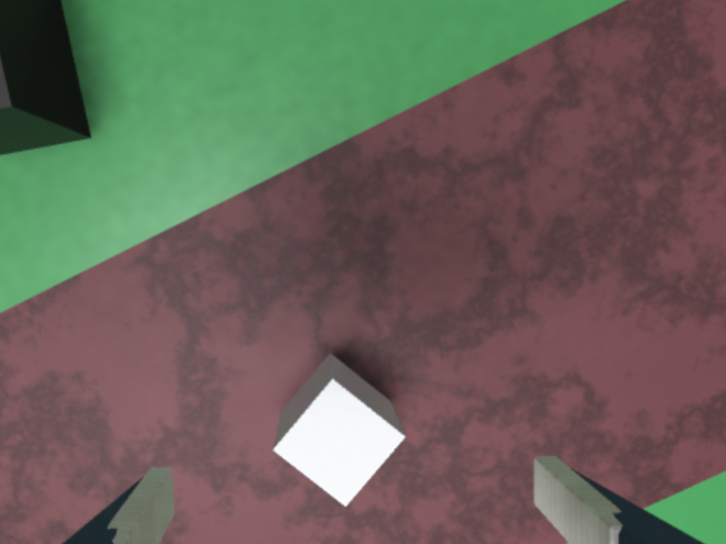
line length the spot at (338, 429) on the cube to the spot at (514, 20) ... 22.1cm
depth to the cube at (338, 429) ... 20.3cm
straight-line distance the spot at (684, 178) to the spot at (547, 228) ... 7.5cm
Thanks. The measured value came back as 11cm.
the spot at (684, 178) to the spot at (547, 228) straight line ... 11cm
